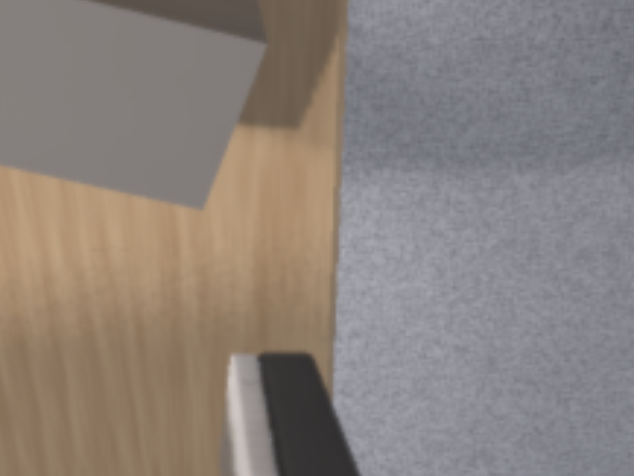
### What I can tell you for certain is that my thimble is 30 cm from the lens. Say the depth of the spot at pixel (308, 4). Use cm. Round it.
Around 19 cm

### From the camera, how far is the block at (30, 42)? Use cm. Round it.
Around 15 cm

